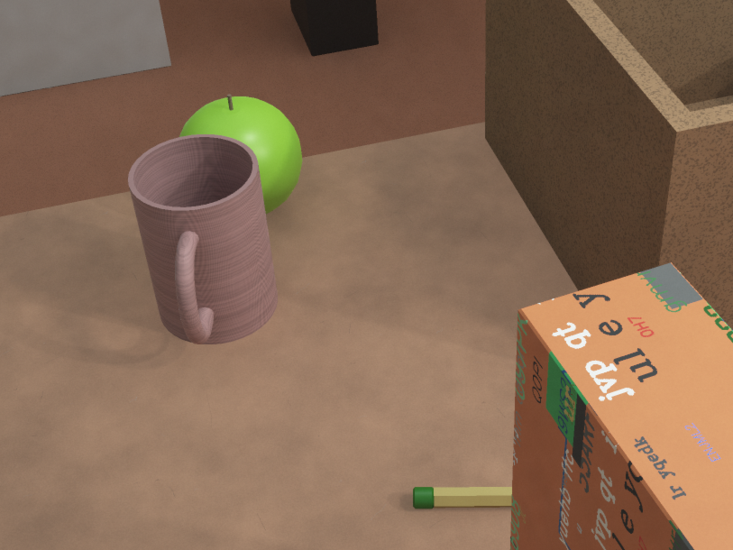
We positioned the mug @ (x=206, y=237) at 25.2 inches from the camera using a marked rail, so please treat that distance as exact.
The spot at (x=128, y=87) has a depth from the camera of 102.4 inches.
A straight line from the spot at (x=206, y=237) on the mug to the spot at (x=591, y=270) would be 8.6 inches long.
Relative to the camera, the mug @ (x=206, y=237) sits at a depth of 25.2 inches.
